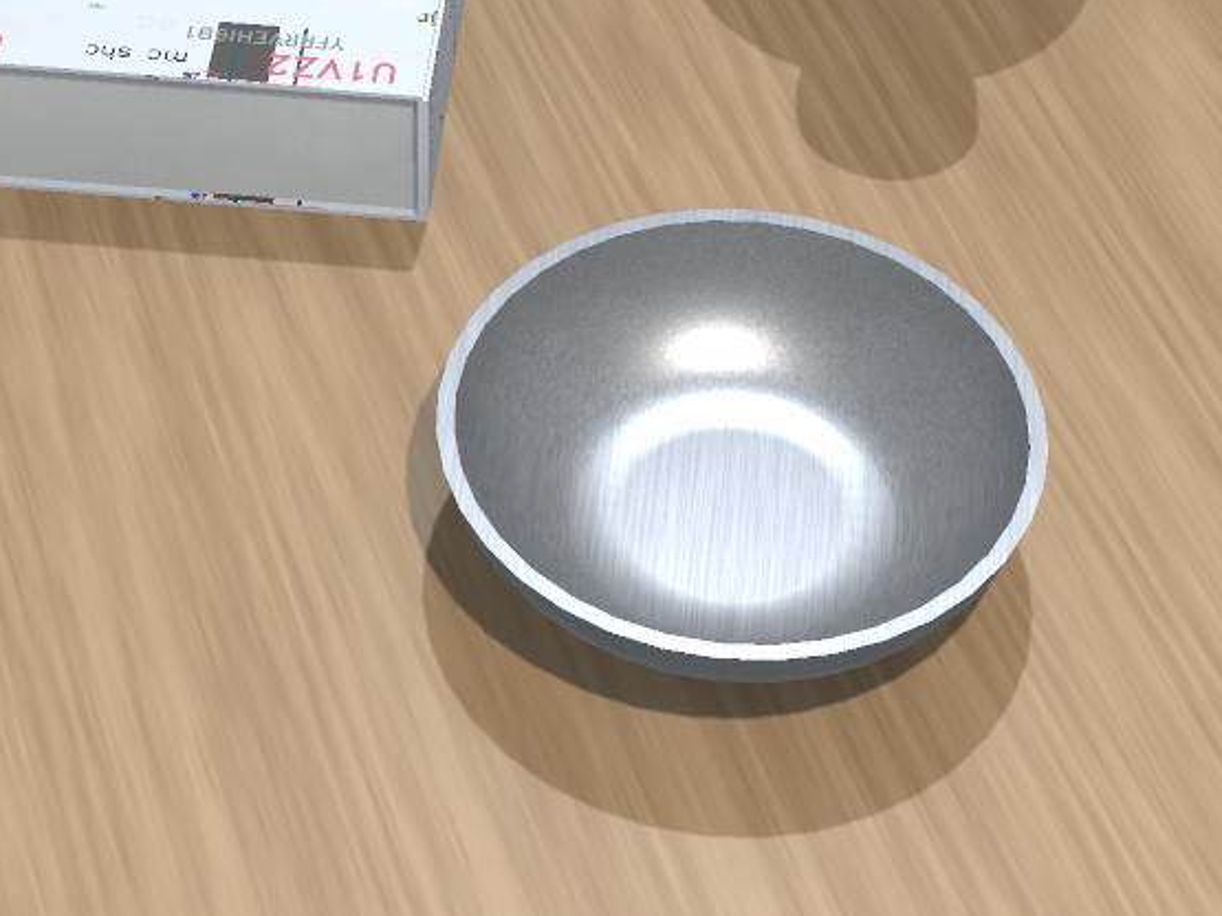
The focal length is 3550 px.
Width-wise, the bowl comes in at 10 cm.
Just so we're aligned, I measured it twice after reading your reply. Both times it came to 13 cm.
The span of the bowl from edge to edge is 13 cm.
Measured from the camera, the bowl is 80 cm away.
